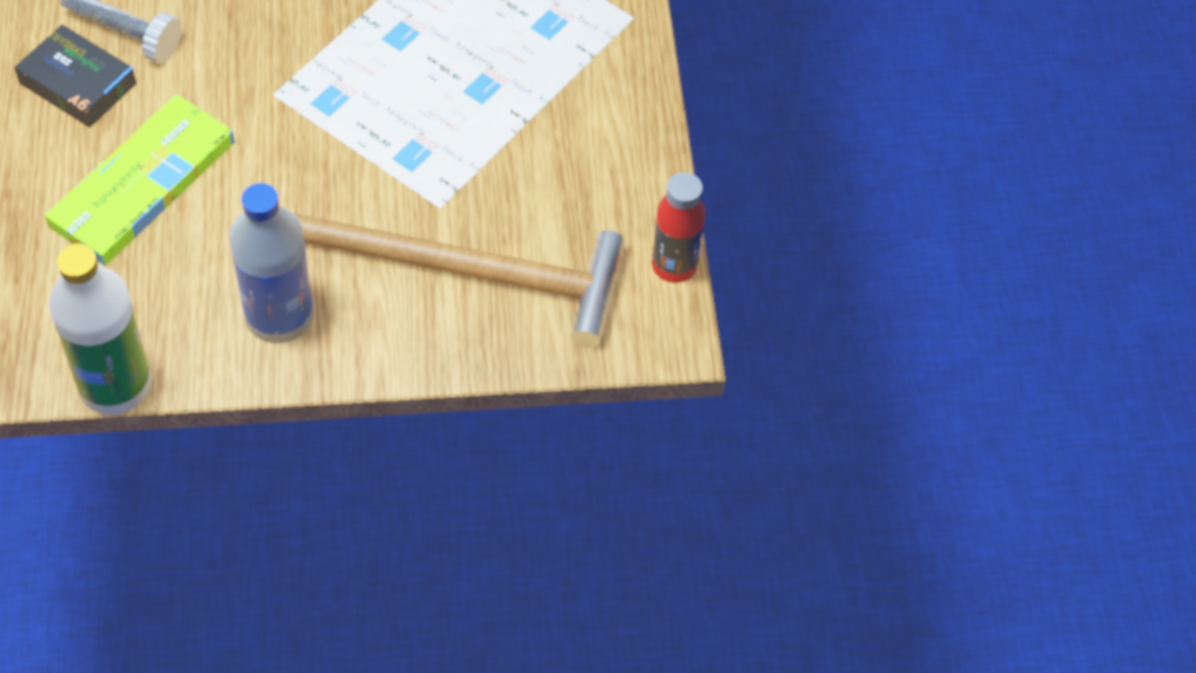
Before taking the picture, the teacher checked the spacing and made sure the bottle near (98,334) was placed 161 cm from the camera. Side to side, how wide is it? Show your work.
Depth = 161.0 cm (from the question)
Endpoints: (61, 340), (135, 316)
Size in the image = sqrt((135 - 61)**2 + (340 - 316)**2) = 78 px
Focal length ~ 2030 px
Real size = depth * size in the image / focal length = 161.0 * 78 / 2030 = 6.2 cm
